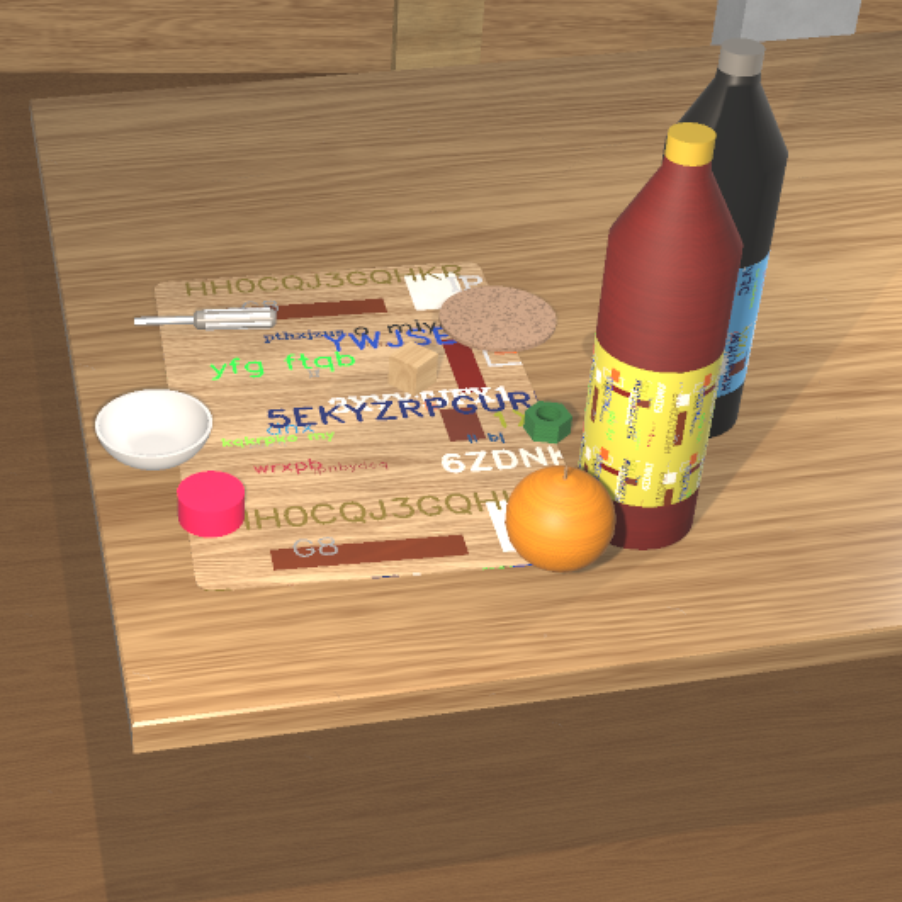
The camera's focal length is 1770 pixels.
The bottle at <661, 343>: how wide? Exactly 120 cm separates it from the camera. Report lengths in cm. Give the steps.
Distance ≈ 120.0 cm (from the question)
Edges: (596, 327), (724, 344)
Size in the image = √((724 − 596)² + (344 − 327)²) = 129 px
True size = distance × size in the image / focal length = 120.0 × 129 / 1770 = 8.7 cm
